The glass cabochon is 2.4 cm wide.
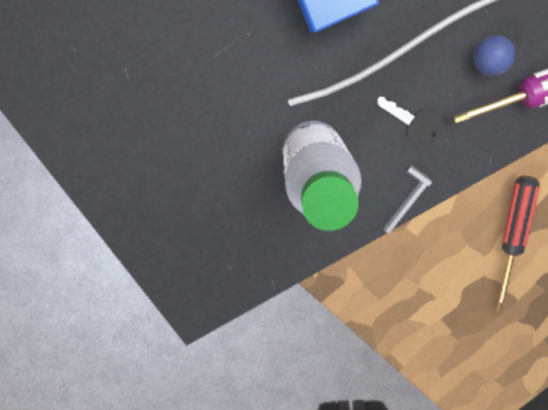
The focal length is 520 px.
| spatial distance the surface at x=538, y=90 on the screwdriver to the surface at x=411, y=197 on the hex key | 11.9 cm |
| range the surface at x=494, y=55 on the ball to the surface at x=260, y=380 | 135.8 cm |
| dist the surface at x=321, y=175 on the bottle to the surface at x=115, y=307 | 131.2 cm |
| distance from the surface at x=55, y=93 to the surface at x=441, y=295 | 34.4 cm |
